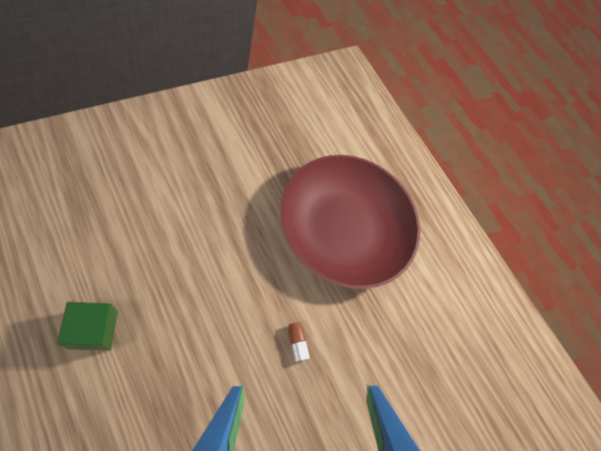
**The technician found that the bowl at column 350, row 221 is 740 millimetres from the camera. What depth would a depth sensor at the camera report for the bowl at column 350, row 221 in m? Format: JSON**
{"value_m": 0.74}

